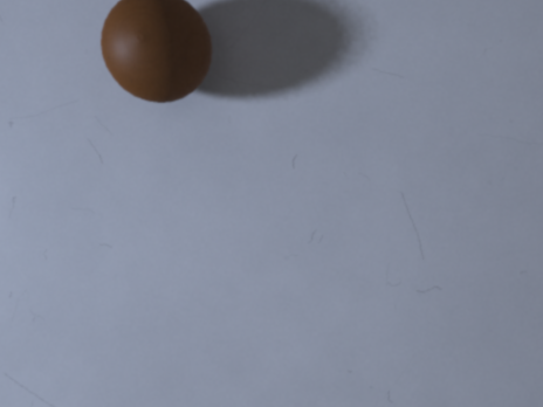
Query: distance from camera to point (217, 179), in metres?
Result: 0.24 meters
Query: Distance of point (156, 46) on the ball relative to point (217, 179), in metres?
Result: 0.06 meters
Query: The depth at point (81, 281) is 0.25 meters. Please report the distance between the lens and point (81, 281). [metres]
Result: 0.25 meters
